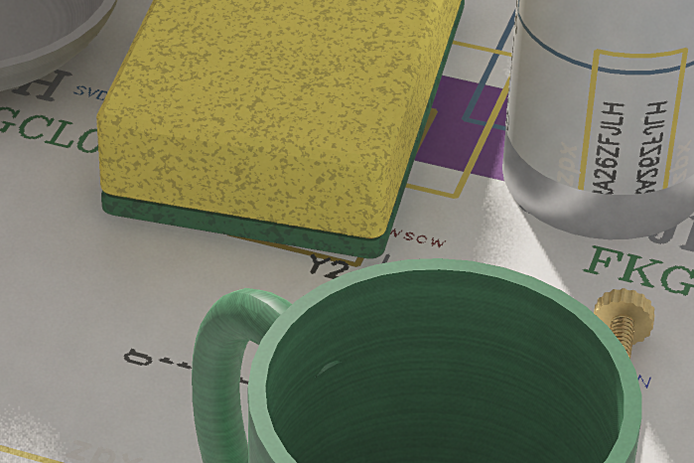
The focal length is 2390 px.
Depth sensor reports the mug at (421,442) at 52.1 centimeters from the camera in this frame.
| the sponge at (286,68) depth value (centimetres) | 68 |
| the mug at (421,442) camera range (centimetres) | 52.1 |
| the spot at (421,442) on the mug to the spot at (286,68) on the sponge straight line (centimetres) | 18.7 |
